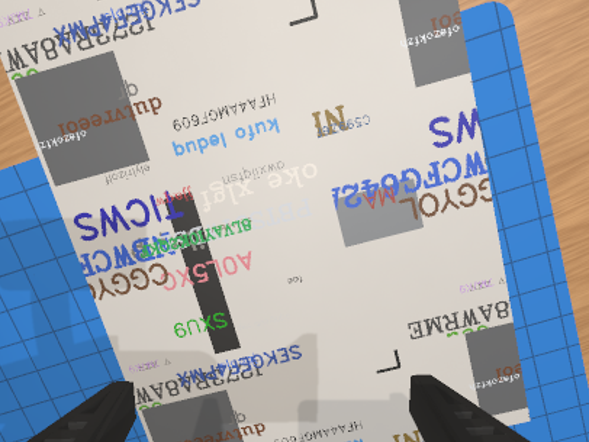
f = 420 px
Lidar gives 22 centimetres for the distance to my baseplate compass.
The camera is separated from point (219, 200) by 20.8 centimetres.
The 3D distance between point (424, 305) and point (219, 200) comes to 11.9 centimetres.
